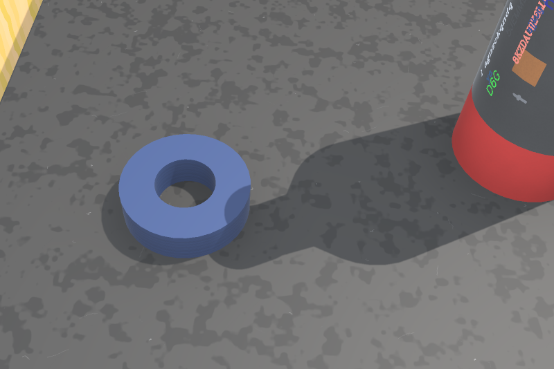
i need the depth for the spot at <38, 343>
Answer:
292 mm
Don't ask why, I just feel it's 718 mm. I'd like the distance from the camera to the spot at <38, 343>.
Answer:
292 mm
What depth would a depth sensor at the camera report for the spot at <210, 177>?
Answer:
343 mm
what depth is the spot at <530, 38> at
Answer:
293 mm
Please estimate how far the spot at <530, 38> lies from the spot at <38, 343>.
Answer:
267 mm
